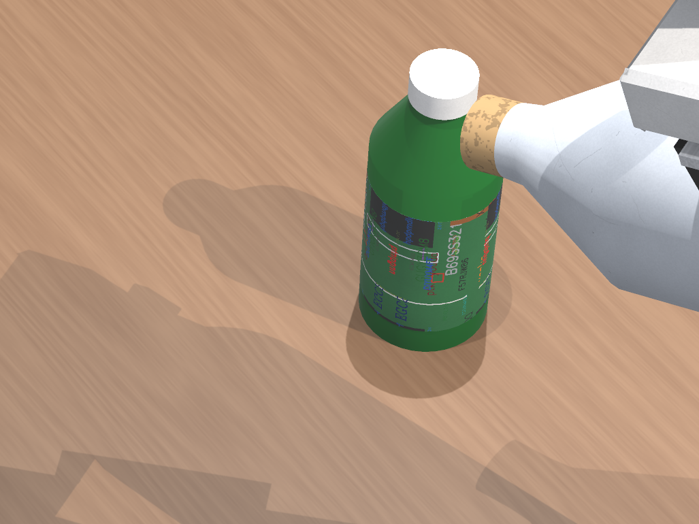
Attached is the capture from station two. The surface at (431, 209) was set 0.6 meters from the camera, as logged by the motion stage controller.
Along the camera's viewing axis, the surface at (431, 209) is 0.6 meters out.
